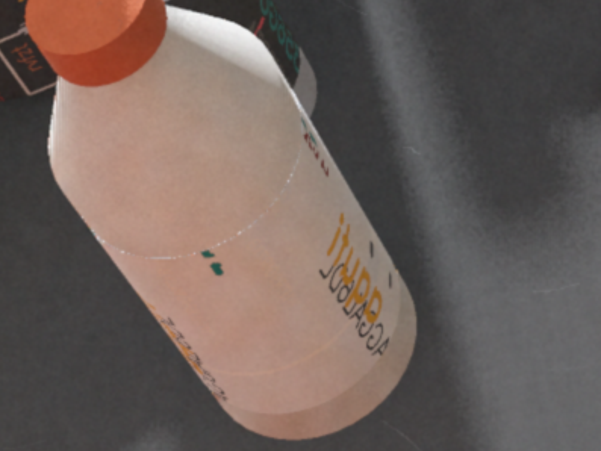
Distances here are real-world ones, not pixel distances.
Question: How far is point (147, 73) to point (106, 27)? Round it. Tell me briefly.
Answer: 2 centimeters

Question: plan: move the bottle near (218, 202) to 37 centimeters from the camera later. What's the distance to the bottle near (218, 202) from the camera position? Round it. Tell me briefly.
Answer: Looks like 65 centimeters.

